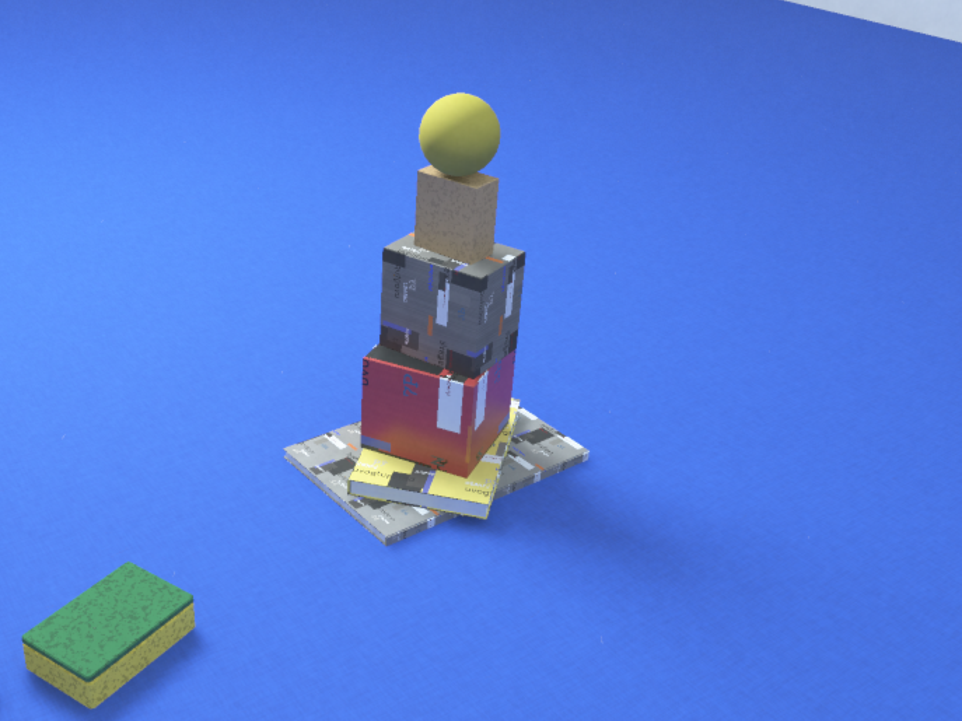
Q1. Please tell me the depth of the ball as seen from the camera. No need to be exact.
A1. about 94 cm

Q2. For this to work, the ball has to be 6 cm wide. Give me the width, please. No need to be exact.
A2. about 7 cm

